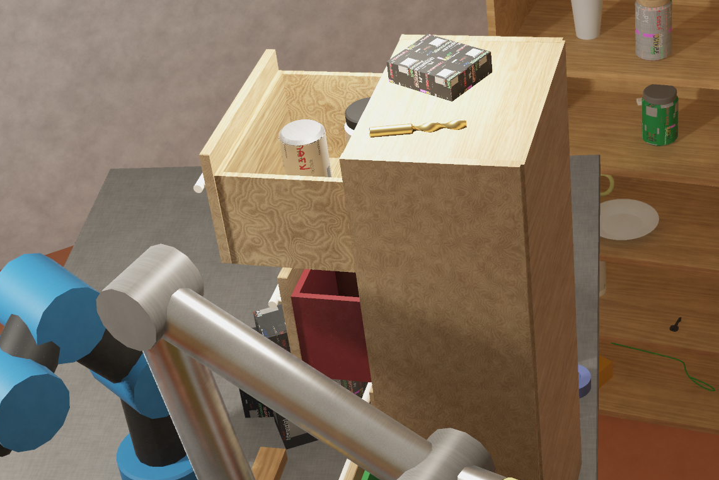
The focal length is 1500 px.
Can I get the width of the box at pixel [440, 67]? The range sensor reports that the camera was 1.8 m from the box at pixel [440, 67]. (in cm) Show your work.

Distance ~ 180.0 cm (from the question)
Edge pixels: (395, 54), (481, 79)
Apparent size = sqrt((481 - 395)**2 + (79 - 54)**2) = 90 px
Physical size = distance * apparent size / focal length = 180.0 * 90 / 1500 = 10.8 cm
